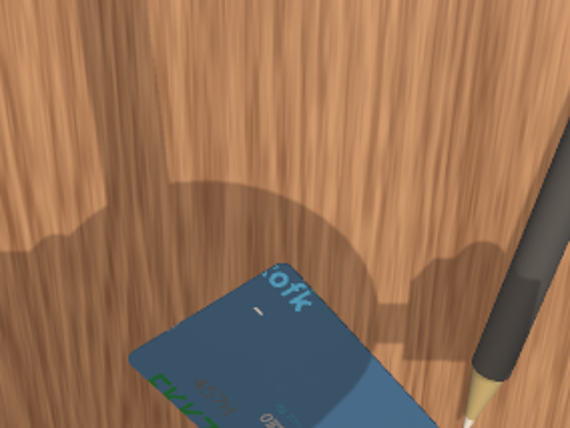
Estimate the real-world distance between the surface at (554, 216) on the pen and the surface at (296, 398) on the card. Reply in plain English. Straight line: 89 mm.
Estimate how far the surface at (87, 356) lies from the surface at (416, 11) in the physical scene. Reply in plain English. My estimate is 127 mm.
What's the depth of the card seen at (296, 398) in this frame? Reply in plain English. Roughly 255 mm from the viewpoint.
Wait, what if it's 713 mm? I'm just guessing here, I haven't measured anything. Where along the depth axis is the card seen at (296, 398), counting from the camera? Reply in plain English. The depth is 255 mm.
